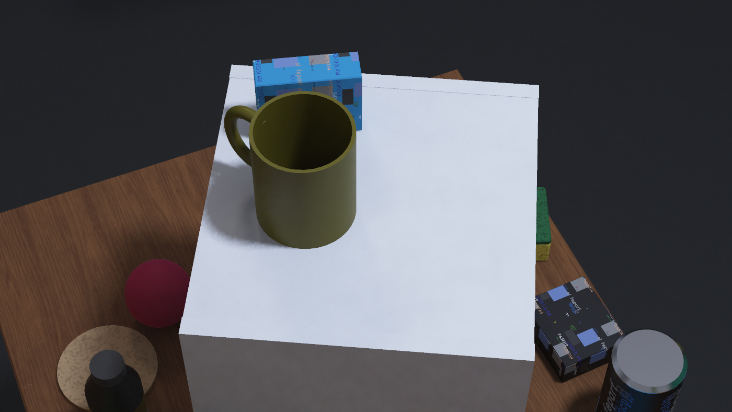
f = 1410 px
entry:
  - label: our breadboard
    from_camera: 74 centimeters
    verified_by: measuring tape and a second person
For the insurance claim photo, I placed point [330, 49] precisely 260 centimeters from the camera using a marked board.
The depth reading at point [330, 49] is 260 centimeters.
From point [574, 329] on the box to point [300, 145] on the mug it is 40.5 centimeters.
